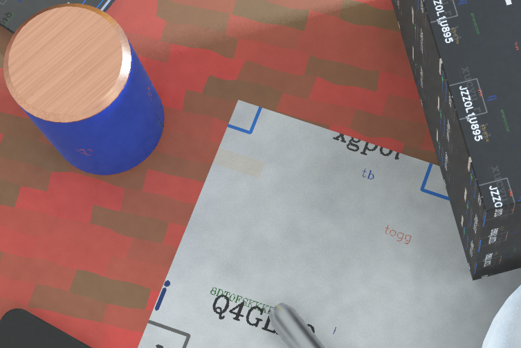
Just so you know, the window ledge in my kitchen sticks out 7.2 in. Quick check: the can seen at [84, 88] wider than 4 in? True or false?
False
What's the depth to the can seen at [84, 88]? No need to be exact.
29 in
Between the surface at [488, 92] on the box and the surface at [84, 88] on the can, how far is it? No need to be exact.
9 in
